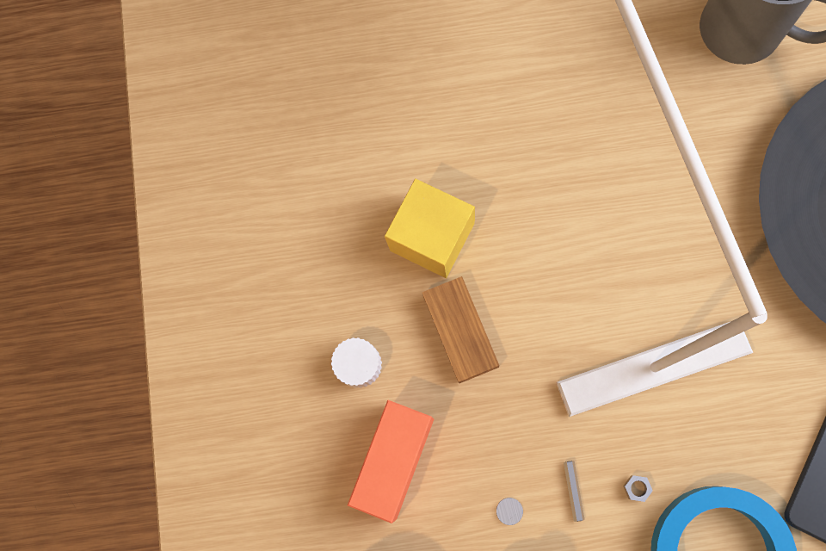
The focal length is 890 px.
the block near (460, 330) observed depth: 29.4 inches
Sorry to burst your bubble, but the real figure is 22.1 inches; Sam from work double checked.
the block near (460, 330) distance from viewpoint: 22.1 inches
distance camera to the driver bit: 21.5 inches
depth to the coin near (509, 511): 21.7 inches
